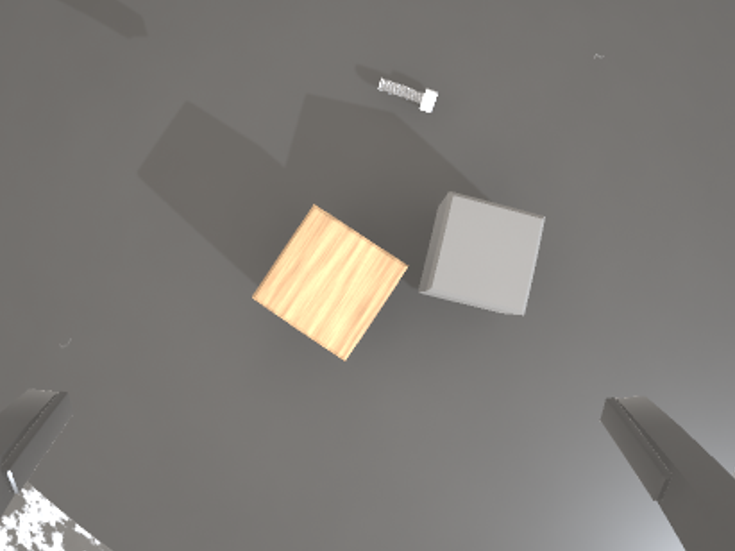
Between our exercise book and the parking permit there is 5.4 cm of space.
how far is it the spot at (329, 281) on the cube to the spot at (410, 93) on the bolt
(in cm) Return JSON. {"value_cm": 8.1}
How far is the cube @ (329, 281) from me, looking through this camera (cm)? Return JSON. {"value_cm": 16.4}
